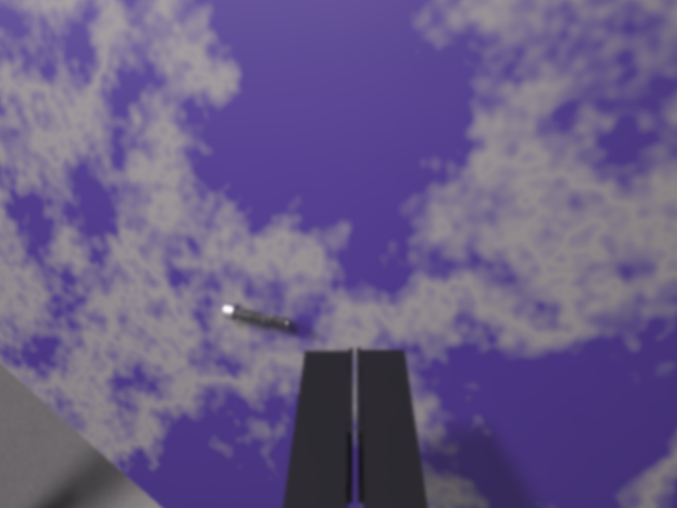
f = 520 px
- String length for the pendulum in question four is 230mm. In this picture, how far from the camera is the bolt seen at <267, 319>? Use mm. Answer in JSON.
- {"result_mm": 194}
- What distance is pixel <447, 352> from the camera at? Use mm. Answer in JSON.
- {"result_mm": 178}
